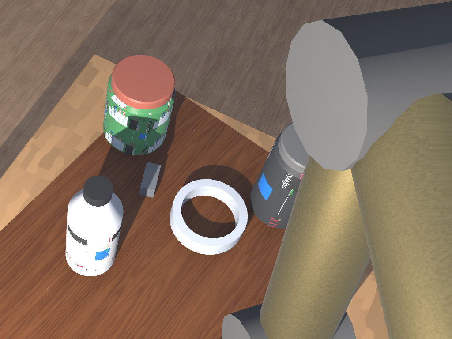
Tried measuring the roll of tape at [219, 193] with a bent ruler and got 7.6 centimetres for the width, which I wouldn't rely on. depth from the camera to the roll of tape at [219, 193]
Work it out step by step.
Physical span: about 9.7 cm
Edge pixels: (173, 199), (242, 233)
Span in pixels = sqrt((242 - 173)^2 + (233 - 199)^2) = 77 px
Focal length: about 680 px
Depth = focal length * physical span / span in pixels = 680 * 9.7 / 77 = 85.7 cm
